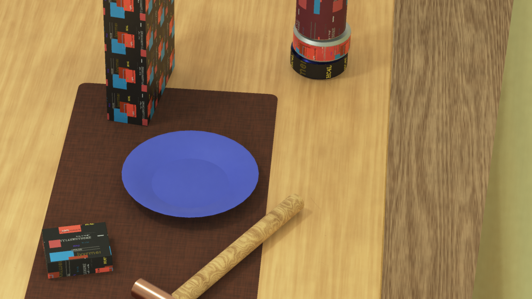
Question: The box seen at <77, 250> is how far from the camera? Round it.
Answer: ~2.2 meters

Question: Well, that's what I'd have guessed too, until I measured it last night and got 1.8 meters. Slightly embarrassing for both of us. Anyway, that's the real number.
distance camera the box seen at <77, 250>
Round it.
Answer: 1.8 meters

